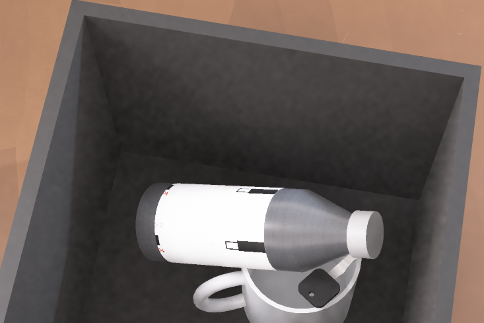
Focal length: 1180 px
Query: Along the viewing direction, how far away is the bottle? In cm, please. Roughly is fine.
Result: Roughly 75 cm.
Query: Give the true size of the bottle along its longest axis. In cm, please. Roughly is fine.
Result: Roughly 17 cm.
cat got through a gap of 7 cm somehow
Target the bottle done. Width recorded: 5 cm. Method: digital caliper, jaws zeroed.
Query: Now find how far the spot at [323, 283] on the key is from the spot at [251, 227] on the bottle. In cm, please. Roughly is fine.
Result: Roughly 7 cm.
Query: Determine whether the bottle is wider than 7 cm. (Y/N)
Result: N.
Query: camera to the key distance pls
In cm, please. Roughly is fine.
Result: Roughly 76 cm.
